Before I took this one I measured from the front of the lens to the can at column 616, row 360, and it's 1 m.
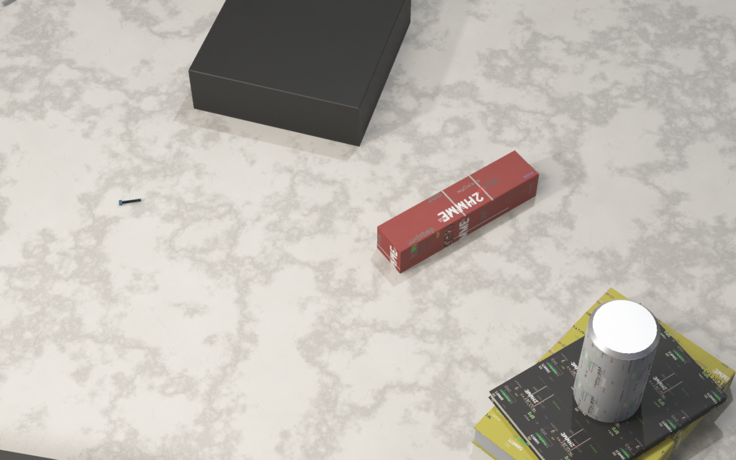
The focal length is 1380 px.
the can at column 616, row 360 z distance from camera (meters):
1
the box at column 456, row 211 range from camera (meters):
1.2
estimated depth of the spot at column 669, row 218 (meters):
1.2
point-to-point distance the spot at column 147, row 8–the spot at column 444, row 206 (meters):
0.4
